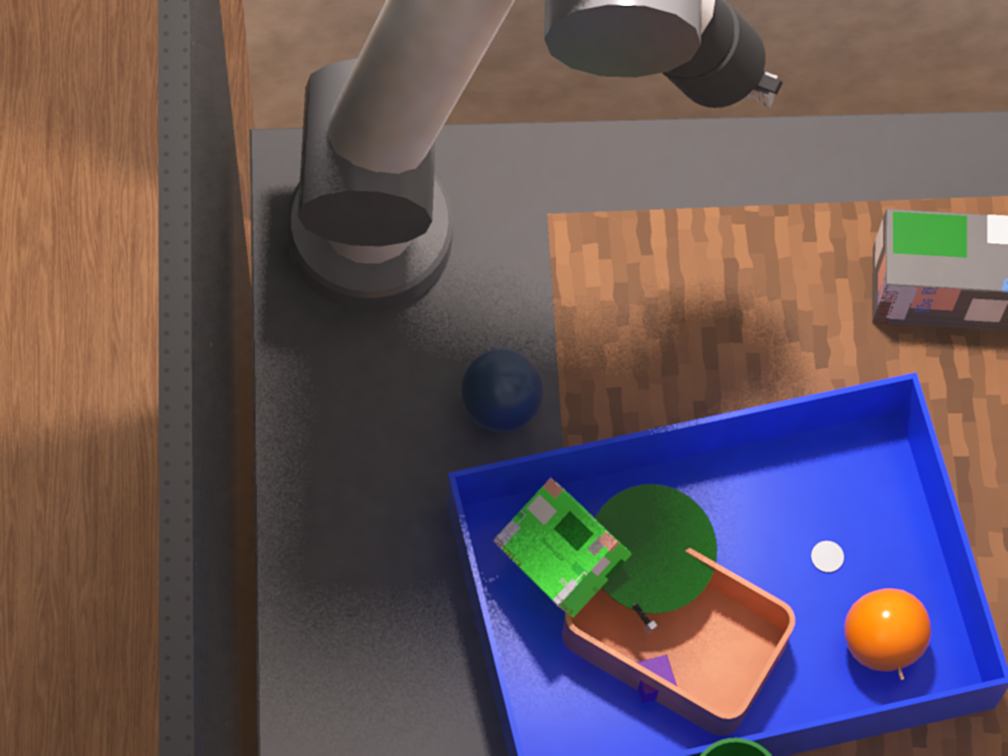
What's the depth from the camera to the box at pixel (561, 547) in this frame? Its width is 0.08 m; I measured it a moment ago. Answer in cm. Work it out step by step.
True span ≈ 8.0 cm, as given
Edge pixels: (521, 509), (602, 586)
Span in pixels = √((602 - 521)² + (586 - 509)²) = 112 px
Focal length ≈ 3140 px
Distance from the camera = focal length × true span / span in pixels = 3140 × 8.0 / 112 = 224.3 cm
